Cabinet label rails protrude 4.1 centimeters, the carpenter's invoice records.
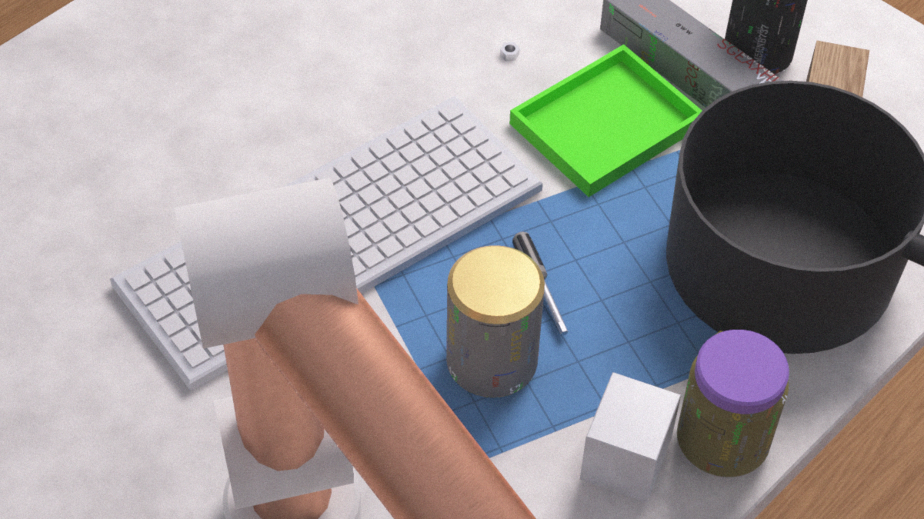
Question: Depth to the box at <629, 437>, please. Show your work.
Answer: Actual size ≈ 5.8 cm
Endpoints: (592, 423), (666, 450)
Size in pixels = √((666 − 592)² + (450 − 423)²) = 79 px
Focal length ≈ 1600 px
Distance from the camera = focal length × actual size / size in pixels = 1600 × 5.8 / 79 = 117.5 cm
